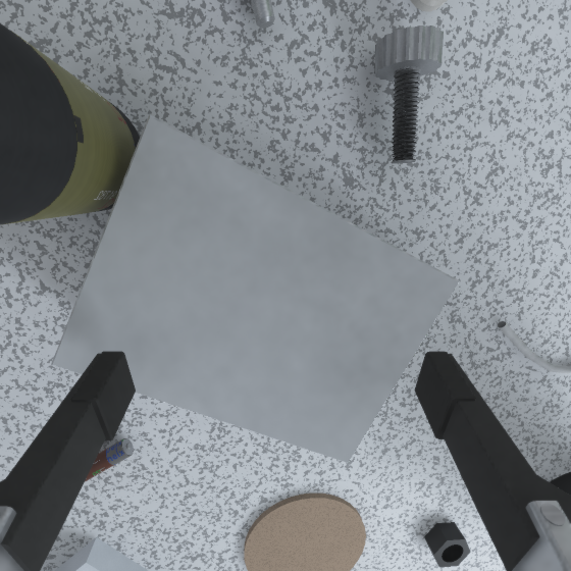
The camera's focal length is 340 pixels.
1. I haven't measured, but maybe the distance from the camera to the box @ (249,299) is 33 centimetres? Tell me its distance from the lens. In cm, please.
14 centimetres.
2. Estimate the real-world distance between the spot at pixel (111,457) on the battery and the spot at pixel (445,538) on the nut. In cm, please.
24 centimetres.
